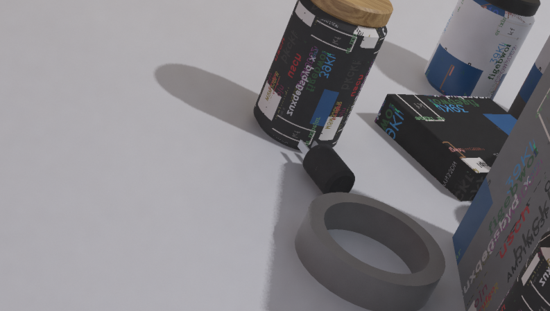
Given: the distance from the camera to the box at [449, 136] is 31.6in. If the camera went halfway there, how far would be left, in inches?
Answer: That comes to 15.8in.
